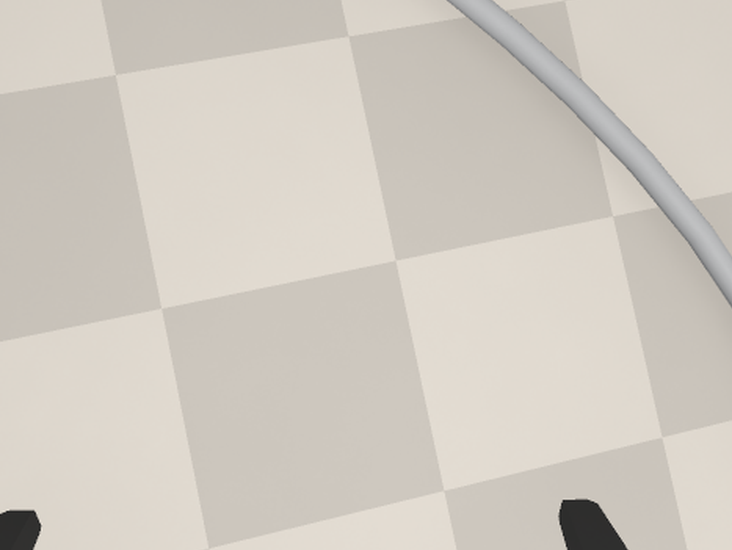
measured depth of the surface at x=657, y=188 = 15cm
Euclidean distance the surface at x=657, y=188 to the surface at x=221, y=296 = 10.5cm
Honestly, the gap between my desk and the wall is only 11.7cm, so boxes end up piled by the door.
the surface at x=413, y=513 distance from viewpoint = 14.7cm
